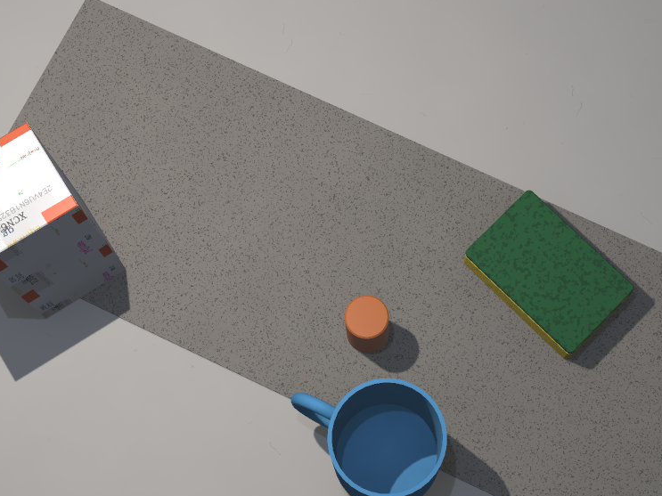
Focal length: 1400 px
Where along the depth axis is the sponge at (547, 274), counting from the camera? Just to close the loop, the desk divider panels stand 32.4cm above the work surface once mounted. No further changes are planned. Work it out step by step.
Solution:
Real span ≈ 11.4 cm
Edge pixels: (494, 222), (601, 324)
Span in pixels = √((601 − 494)² + (324 − 222)²) = 148 px
Depth = focal length × real span ÷ span in pixels = 1400 × 11.4 ÷ 148 = 107.8 cm
